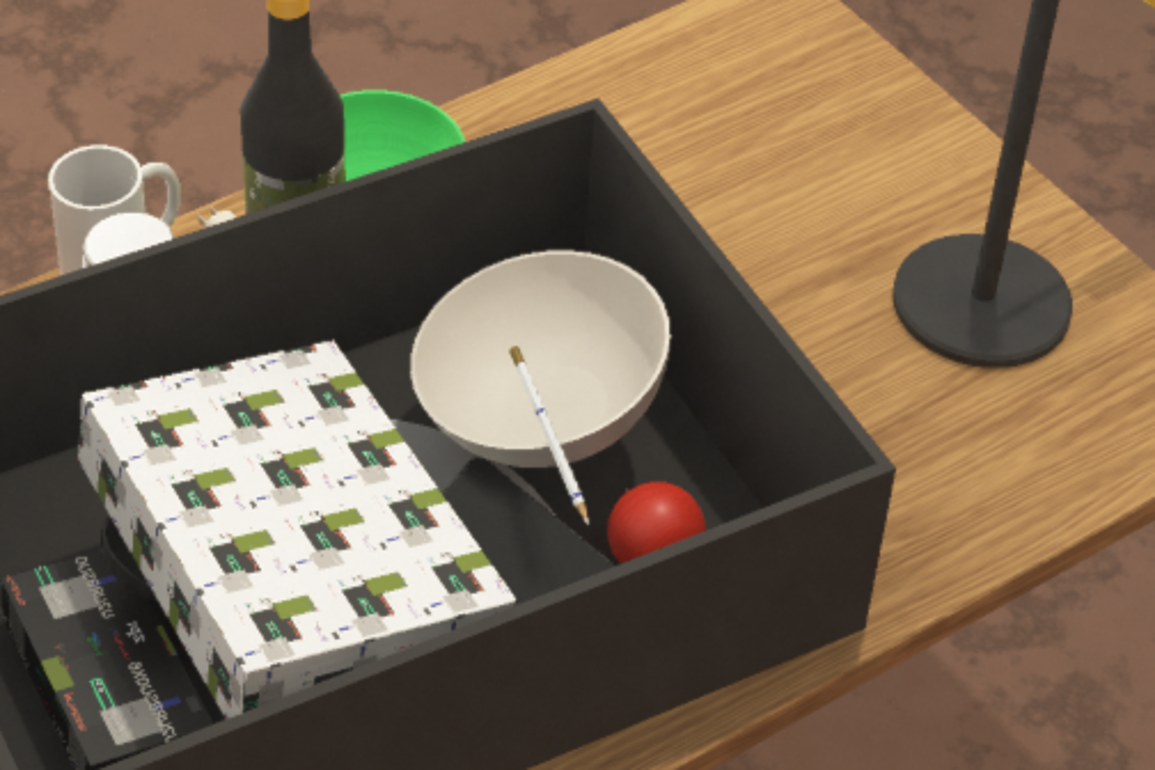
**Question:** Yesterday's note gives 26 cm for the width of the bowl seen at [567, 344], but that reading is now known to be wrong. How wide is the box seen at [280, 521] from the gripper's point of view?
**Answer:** around 20 cm

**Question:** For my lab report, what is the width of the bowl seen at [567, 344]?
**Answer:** around 18 cm

